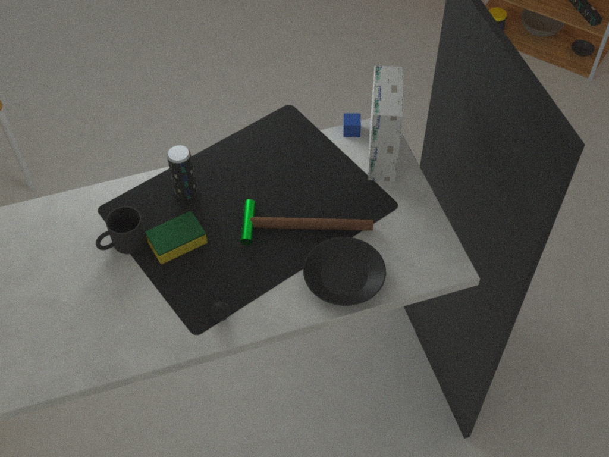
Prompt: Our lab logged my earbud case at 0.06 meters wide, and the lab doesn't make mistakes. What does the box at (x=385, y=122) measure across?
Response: roughly 0.07 meters

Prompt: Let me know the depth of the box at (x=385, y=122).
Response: roughly 1.72 meters

